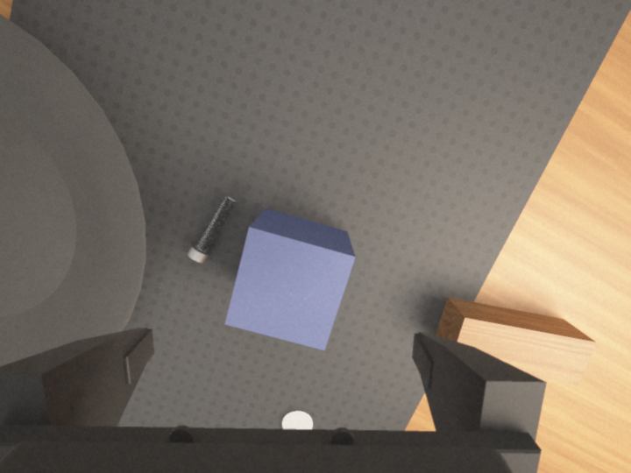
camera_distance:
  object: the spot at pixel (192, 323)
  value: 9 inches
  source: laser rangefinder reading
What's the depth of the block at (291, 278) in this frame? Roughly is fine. The camera is 7 inches from the block at (291, 278).
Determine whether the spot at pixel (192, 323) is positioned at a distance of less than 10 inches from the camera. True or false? True.
